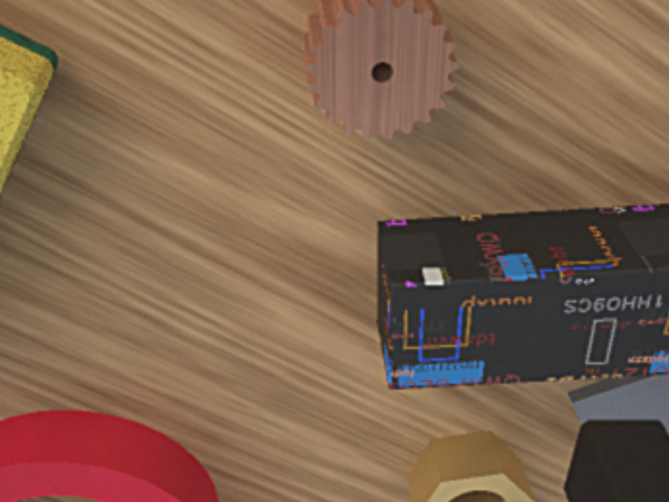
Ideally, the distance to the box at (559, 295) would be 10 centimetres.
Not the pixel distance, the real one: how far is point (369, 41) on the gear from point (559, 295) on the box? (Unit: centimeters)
9.2
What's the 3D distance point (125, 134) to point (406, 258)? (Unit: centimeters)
8.9
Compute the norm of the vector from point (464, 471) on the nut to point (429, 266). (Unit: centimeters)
10.2
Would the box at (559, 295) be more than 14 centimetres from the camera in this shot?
Yes.
